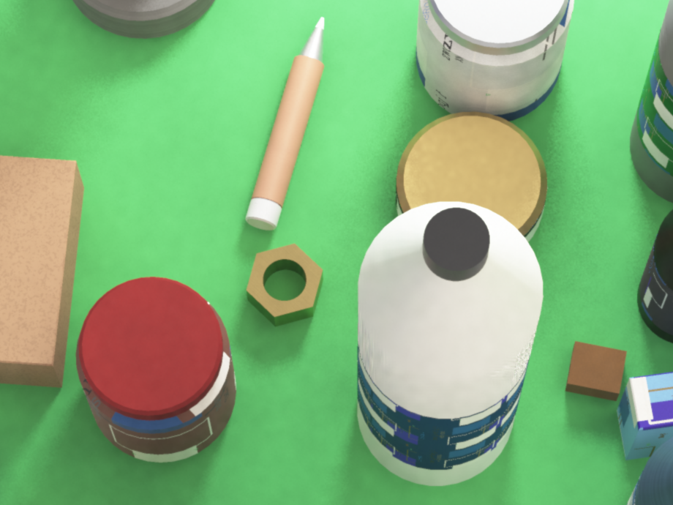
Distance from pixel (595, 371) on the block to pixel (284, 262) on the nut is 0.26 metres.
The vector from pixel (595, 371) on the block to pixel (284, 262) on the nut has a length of 0.26 metres.
